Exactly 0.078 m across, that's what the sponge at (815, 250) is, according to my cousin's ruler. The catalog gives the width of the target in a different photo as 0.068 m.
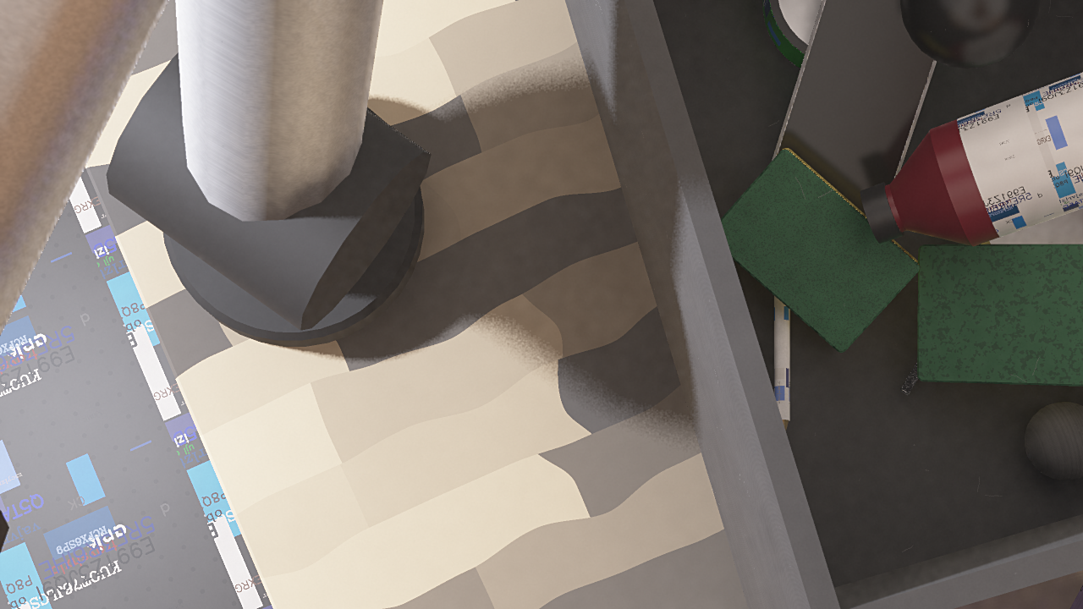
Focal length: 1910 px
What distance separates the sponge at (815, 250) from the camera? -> 1.256 m.
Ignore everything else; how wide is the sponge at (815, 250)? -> 0.078 m.
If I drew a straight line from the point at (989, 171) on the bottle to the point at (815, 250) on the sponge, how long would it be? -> 0.135 m.
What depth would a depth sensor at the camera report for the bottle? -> 1.172 m.
